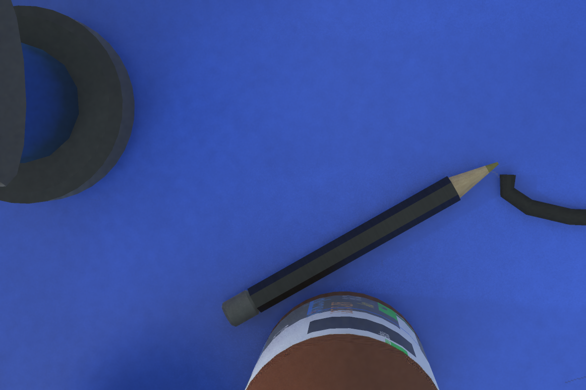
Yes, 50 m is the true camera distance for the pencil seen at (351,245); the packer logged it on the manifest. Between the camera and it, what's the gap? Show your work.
50 m can't be right, so I'll go by the picture.
True size ~ 11.5 cm
Edges: (225, 316), (498, 163)
Apparent size = sqrt((498 - 225)**2 + (316 - 163)**2) = 313 px
Focal length ~ 1370 px
Distance = focal length * true size / apparent size = 1370 * 11.5 / 313 = 50.3 cm
